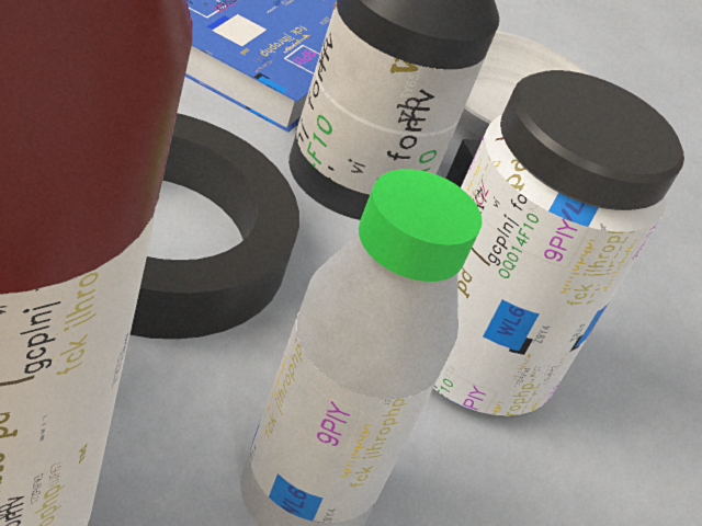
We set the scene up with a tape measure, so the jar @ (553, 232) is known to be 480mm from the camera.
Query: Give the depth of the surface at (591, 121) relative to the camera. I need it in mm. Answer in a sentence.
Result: It's 488mm away.
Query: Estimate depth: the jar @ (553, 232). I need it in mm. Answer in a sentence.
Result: It's 480mm away.
